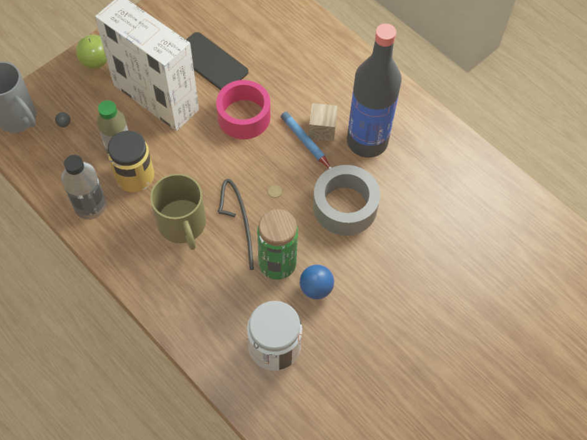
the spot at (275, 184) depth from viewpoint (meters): 1.55
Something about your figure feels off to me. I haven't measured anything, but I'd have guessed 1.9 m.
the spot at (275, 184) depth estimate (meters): 1.55
